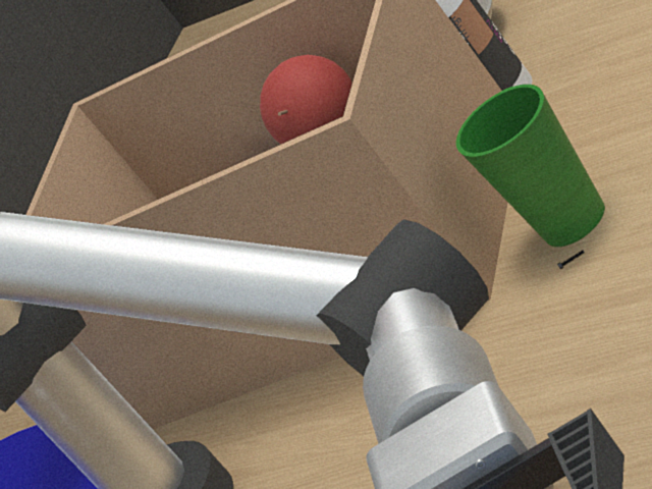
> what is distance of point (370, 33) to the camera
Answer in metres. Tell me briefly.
The depth is 1.51 meters.
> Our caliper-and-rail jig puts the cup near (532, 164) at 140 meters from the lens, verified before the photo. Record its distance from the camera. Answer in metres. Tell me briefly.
Roughly 1.46 meters. The 140 meters figure must have the wrong number or unit.
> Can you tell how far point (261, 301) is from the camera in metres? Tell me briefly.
That's 1.3 meters.
